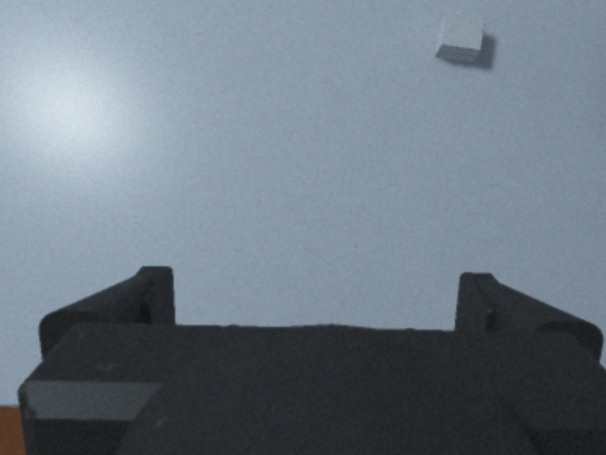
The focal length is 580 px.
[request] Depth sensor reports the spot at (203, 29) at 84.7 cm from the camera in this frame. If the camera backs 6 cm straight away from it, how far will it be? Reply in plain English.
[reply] It works out to 90.7 cm.
